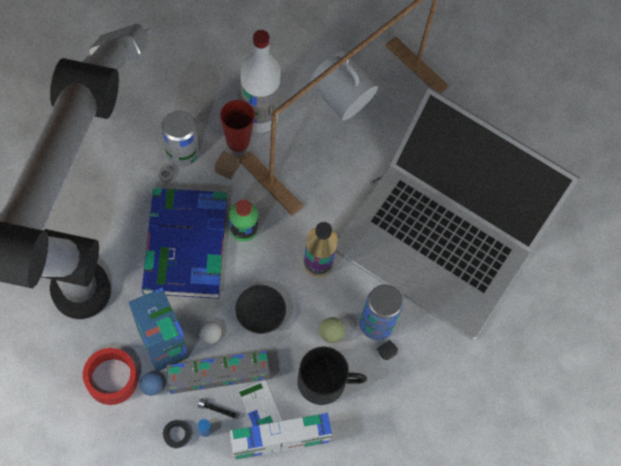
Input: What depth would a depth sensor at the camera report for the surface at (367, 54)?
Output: 2.24m.
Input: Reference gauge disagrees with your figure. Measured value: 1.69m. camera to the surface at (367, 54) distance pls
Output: 1.69m.
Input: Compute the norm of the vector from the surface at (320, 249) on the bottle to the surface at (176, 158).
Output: 0.28m.
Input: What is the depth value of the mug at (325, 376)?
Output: 1.49m.
